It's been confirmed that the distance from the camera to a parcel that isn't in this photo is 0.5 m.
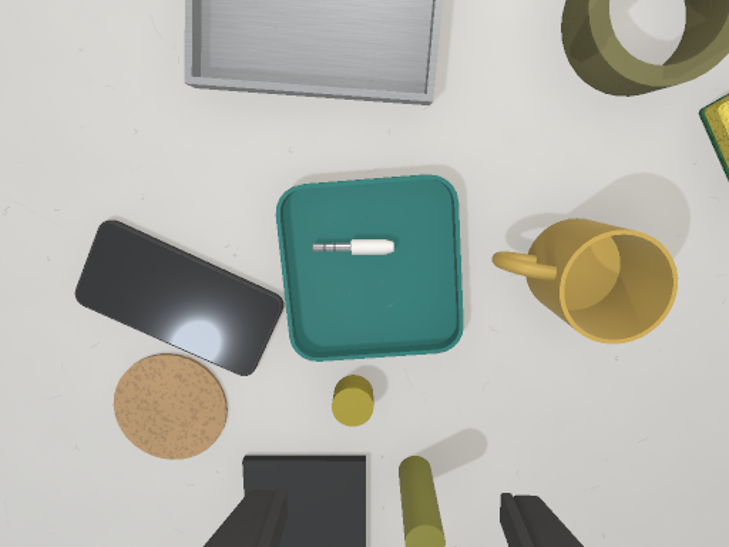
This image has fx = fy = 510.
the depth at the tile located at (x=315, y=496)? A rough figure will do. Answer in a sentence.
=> I'd say 0.44 m.
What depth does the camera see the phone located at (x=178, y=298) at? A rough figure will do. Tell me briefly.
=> About 0.41 m.
